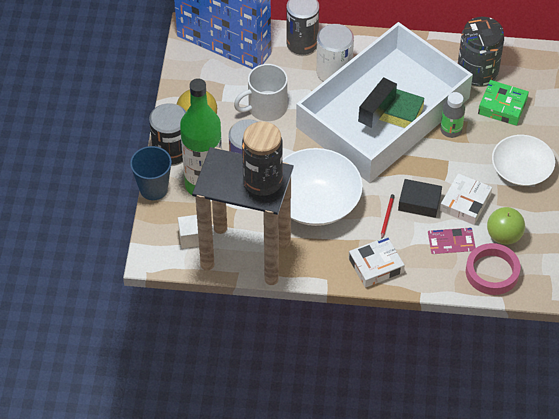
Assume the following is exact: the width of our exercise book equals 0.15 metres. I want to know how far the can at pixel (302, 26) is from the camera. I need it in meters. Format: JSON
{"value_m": 3.32}
